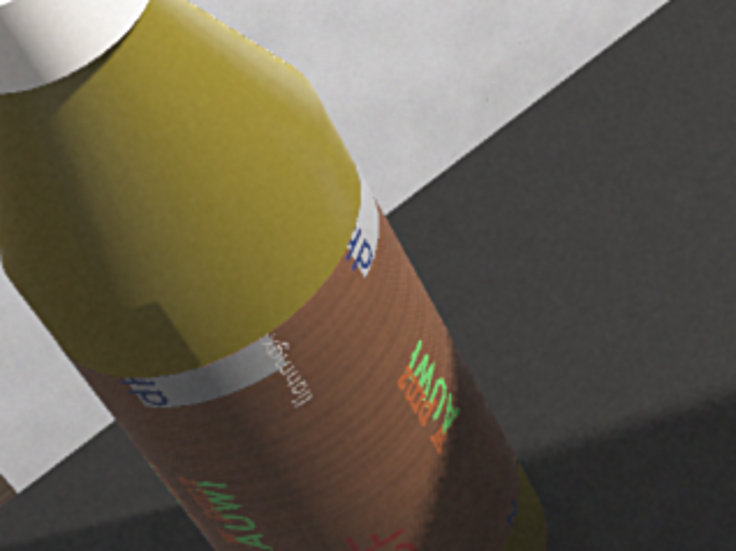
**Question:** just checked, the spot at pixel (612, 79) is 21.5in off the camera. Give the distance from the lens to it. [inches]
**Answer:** 21.5

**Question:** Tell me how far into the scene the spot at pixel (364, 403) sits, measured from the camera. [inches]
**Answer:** 14.9

